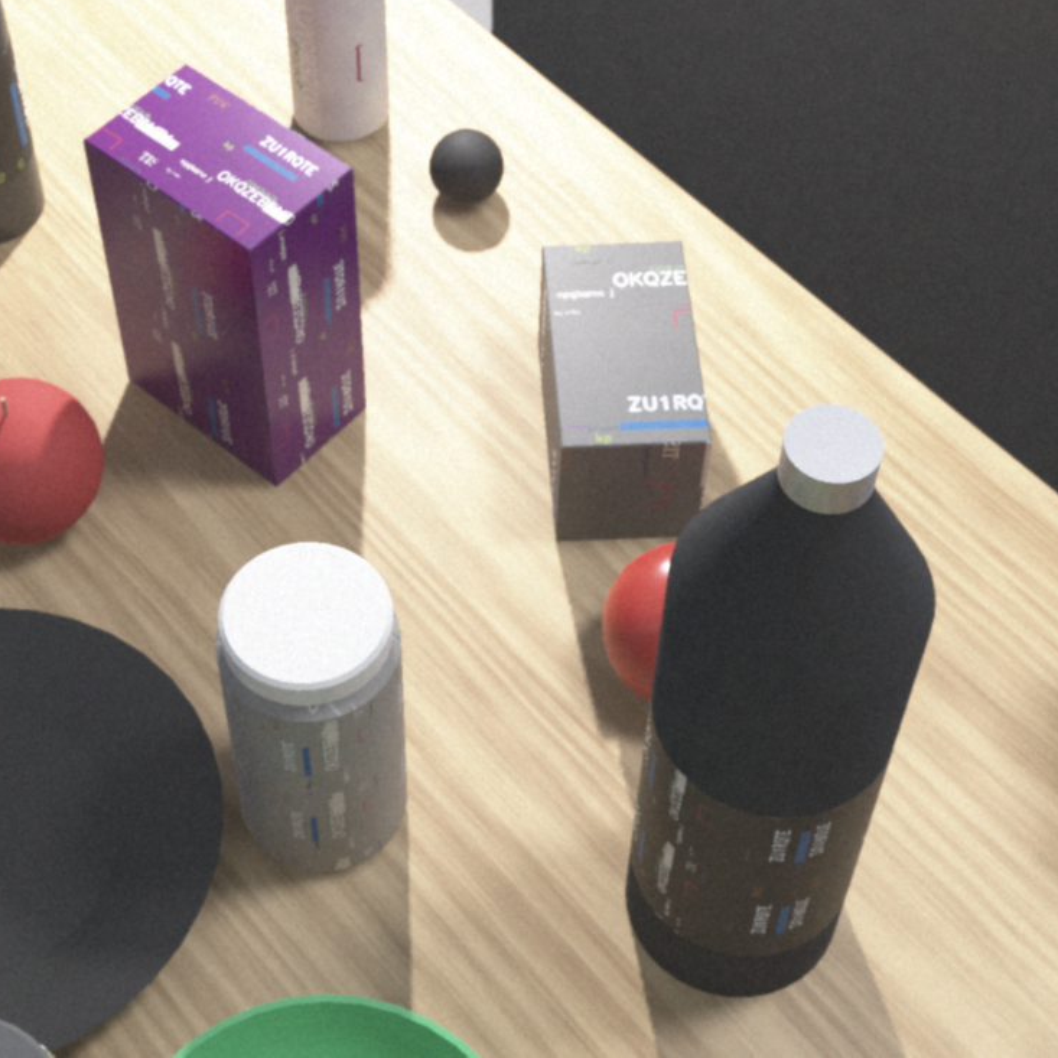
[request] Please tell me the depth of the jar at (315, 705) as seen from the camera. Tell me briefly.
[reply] The camera sees the jar at (315, 705) at a depth of 0.803 m.
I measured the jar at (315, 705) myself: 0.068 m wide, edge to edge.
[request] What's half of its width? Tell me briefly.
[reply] That would be 0.034 m.
